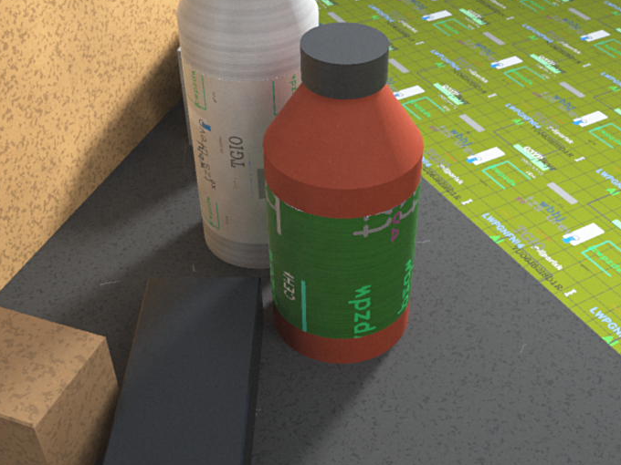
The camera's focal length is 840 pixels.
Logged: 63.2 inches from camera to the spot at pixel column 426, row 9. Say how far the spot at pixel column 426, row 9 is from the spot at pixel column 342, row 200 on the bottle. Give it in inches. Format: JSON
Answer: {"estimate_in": 57.4}
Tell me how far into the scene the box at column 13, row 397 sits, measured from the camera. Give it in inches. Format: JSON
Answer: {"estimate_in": 8.4}
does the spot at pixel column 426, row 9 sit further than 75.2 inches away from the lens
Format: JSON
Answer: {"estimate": false}
